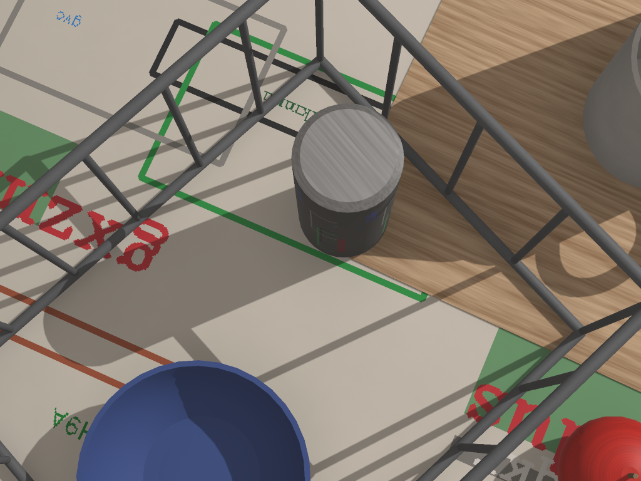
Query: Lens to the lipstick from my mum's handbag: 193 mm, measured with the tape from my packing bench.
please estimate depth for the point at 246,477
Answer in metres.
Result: I'd estimate 0.595m.
